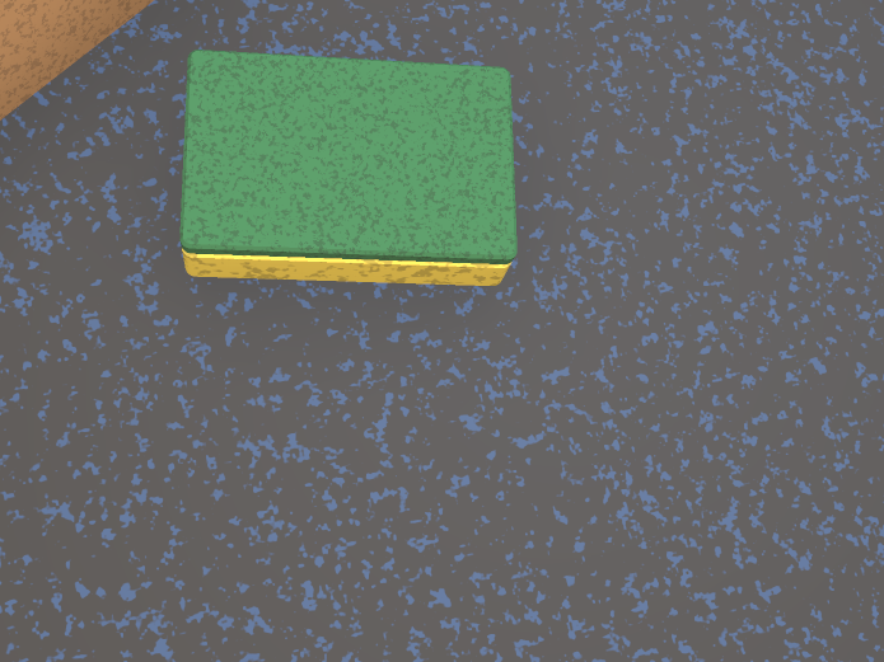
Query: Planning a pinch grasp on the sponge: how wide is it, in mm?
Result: Approximately 67 mm.
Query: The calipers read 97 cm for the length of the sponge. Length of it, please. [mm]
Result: It looks closer to 97 mm, so I'd double-check that 97 cm.
